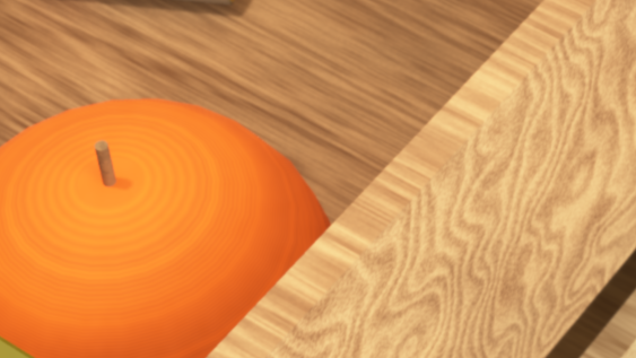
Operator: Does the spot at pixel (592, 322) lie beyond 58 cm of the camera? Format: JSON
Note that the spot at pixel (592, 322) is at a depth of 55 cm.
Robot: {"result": false}
